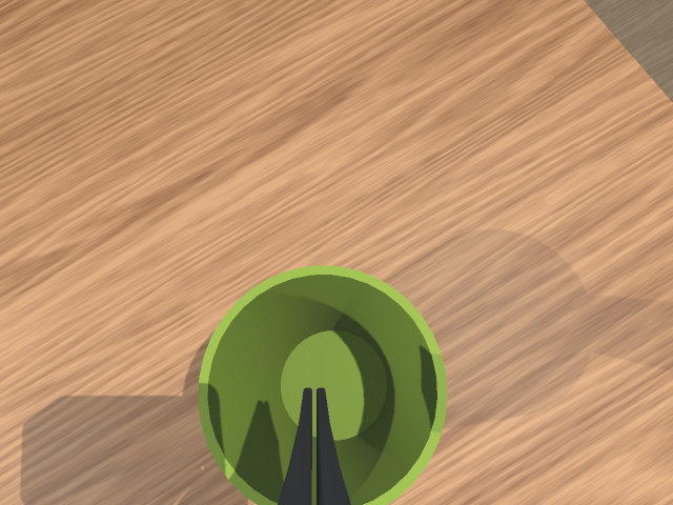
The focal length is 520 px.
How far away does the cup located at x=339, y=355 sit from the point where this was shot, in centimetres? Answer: 23.4 centimetres
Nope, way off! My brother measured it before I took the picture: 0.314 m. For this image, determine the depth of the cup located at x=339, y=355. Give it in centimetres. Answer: 31.4 centimetres
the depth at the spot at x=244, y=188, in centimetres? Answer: 34.8 centimetres
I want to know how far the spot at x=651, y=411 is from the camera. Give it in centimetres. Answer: 30.4 centimetres
